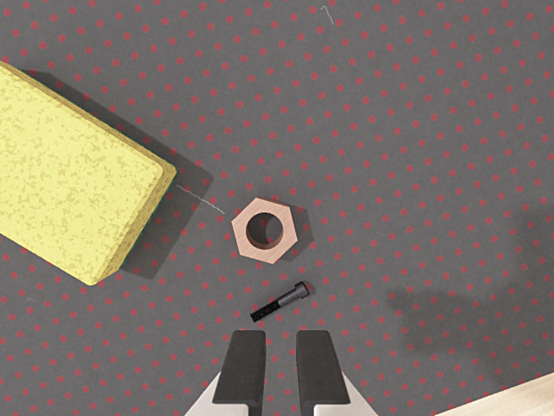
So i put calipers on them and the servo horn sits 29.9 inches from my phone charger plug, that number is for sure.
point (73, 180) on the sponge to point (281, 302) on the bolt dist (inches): 5
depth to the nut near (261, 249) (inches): 7.9
